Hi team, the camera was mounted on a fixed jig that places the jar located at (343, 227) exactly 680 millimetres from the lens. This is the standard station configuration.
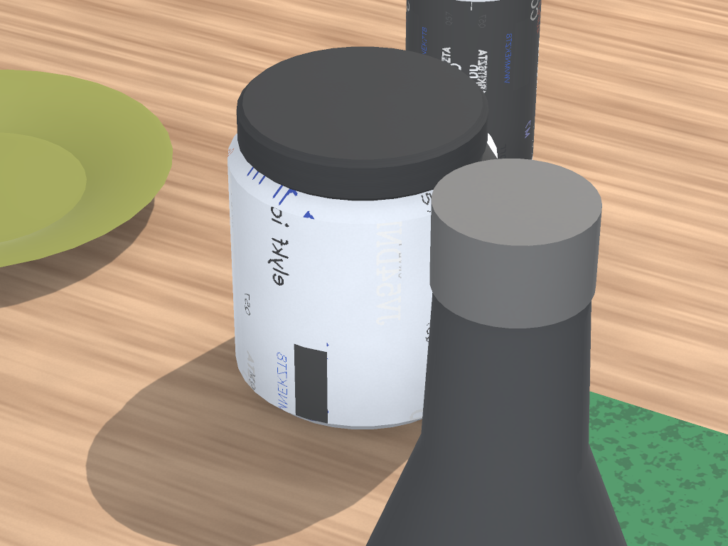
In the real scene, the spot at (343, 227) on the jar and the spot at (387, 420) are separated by 85 millimetres, point to point.
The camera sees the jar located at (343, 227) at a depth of 680 millimetres.
